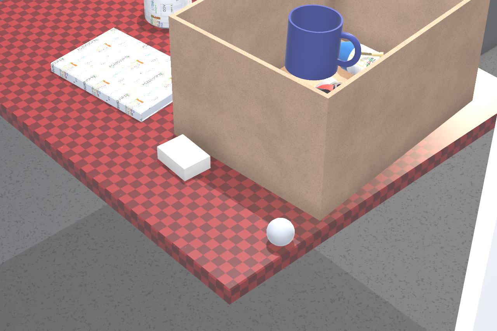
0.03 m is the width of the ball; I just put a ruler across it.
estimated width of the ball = 0.03 m
